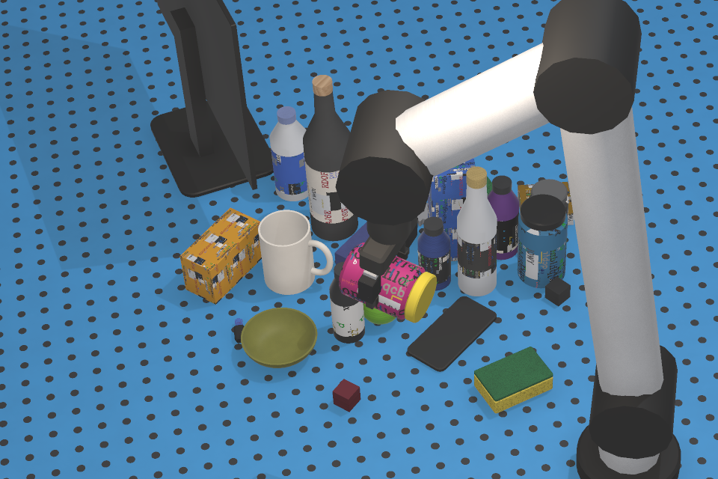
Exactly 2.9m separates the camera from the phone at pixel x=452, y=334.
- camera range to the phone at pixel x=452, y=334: 2.9m
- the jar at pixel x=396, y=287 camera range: 2.46m
